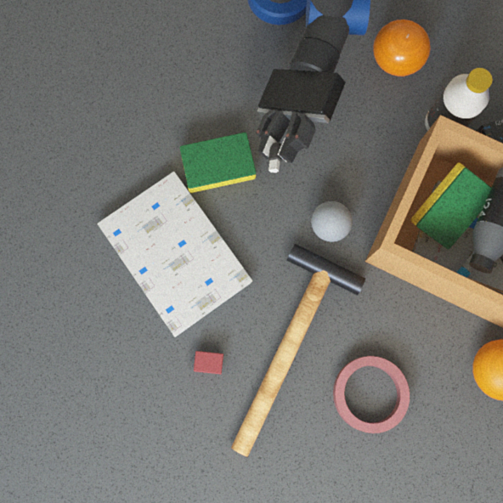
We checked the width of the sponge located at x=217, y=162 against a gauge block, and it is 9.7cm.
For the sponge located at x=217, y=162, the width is 9.7cm.
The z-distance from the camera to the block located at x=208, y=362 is 112.5cm.
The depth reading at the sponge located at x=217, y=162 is 118.5cm.
